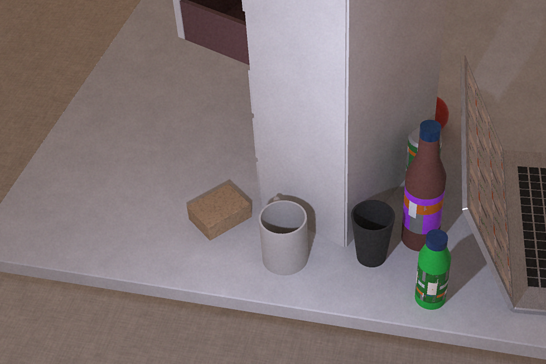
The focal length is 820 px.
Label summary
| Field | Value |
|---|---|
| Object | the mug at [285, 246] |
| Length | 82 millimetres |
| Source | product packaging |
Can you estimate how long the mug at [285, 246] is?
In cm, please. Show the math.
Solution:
True size ≈ 8.2 cm (from the question)
Answer: 8.2 cm
